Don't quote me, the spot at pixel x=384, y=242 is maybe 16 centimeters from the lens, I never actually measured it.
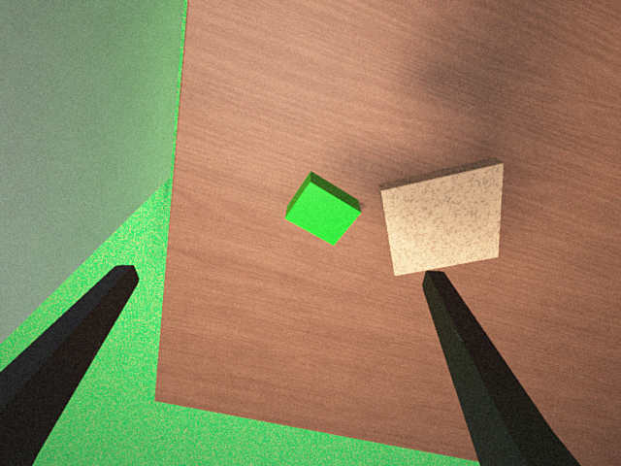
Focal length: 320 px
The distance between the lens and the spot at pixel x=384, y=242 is 42 centimeters.
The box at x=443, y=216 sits 37 centimeters from the camera.
